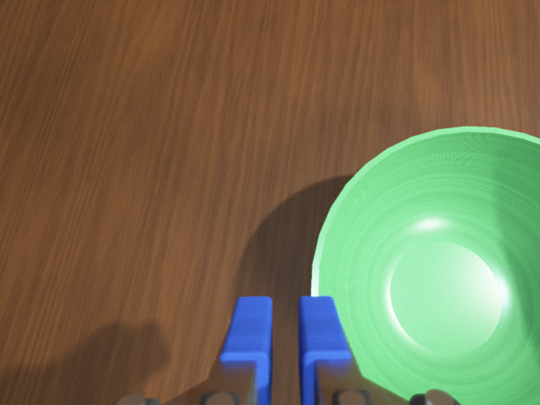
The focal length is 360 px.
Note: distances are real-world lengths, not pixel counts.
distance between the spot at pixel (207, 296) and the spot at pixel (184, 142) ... 108 millimeters
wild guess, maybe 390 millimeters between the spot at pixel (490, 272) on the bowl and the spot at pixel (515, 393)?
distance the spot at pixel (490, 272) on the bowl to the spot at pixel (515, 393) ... 65 millimeters
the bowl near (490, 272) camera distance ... 210 millimeters
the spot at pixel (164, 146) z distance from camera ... 257 millimeters
